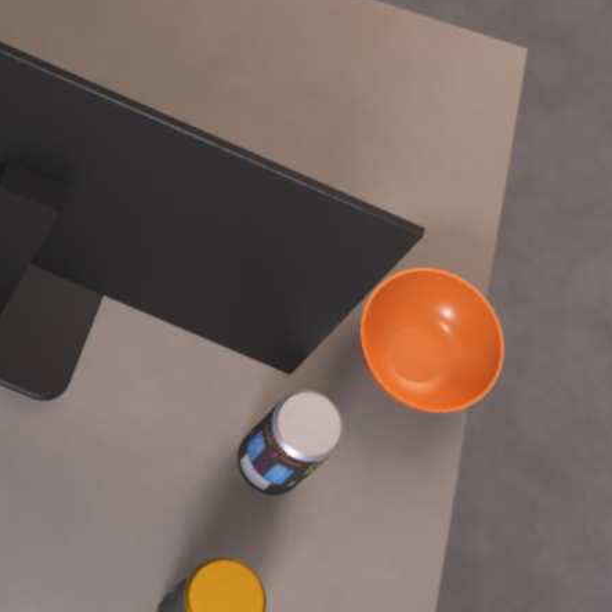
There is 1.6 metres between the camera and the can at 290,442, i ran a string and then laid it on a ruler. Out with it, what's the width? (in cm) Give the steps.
Distance: about 160.0 cm (as stated)
Opposite edges: (265, 417), (315, 468)
Span in pixels = sqrt((315 - 265)^2 + (468 - 417)^2) = 71 px
Focal length: about 2520 px
Physical span = distance * span in pixels / focal length = 160.0 * 71 / 2520 = 4.5 cm
